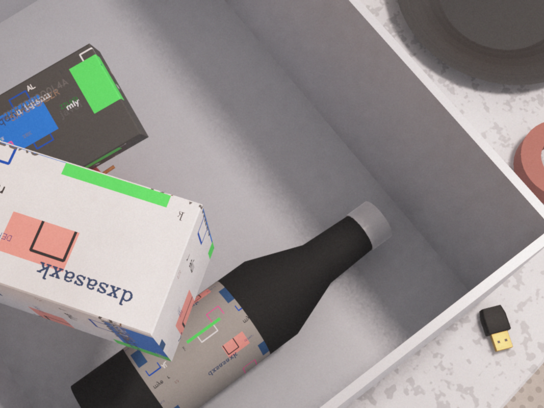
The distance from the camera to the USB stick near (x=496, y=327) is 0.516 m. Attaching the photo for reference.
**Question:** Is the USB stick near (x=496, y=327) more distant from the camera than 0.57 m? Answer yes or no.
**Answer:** no

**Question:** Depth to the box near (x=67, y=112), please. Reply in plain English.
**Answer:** 0.448 m.

